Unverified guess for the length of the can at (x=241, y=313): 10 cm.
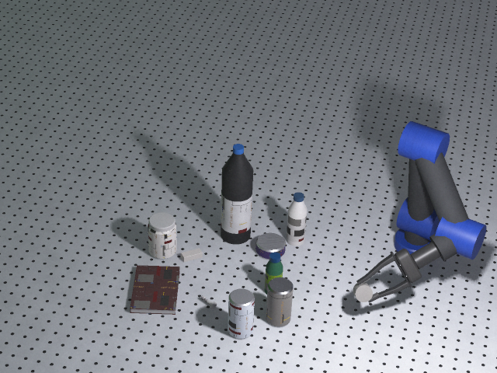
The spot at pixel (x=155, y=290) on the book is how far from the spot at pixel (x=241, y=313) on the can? The Euclidean distance from the spot at pixel (x=241, y=313) on the can to the spot at pixel (x=155, y=290) on the book measures 29 cm.
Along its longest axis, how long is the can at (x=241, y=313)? Along its longest axis, the can at (x=241, y=313) measures 13 cm.
